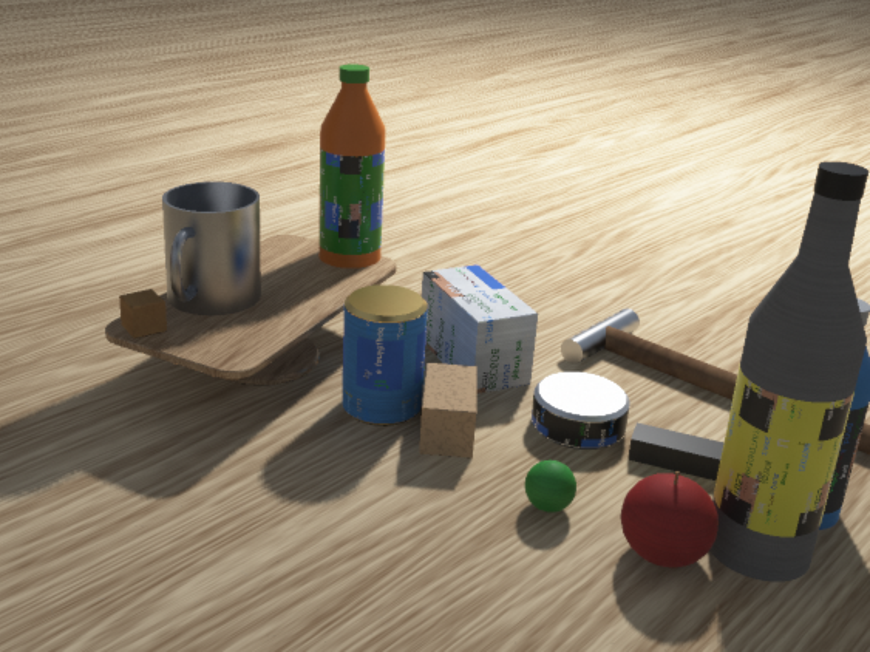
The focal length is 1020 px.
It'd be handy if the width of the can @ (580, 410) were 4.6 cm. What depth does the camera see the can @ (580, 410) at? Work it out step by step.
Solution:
True span ≈ 8.1 cm
Edge pixels: (533, 403), (626, 418)
Apparent span = sqrt((626 - 533)^2 + (418 - 403)^2) = 94 px
Depth = focal length * true span / apparent span = 1020 * 8.1 / 94 = 87.9 cm
